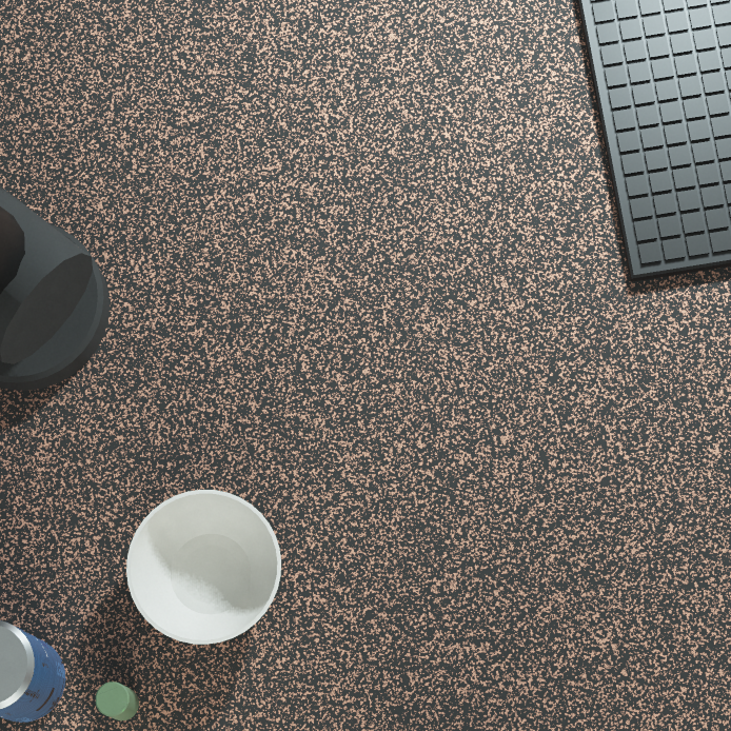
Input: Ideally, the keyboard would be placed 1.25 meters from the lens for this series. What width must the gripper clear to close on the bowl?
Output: 0.12 meters
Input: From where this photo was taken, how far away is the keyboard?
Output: 1.62 meters
